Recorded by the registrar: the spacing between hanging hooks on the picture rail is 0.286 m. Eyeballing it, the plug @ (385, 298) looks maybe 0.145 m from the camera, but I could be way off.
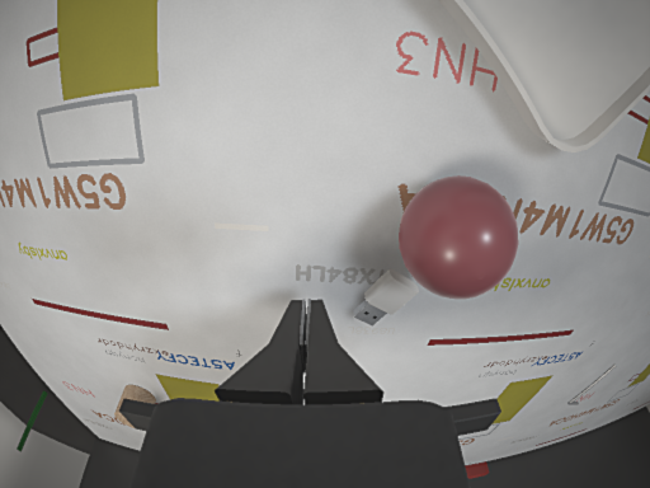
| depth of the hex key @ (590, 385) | 0.233 m |
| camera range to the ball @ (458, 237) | 0.087 m |
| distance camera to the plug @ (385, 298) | 0.141 m |
